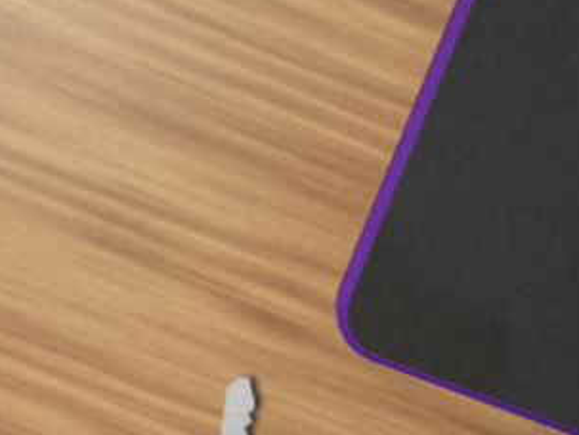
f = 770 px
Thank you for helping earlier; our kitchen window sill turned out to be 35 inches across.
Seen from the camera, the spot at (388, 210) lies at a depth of 5.7 inches.
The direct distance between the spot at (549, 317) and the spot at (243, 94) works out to 2.9 inches.
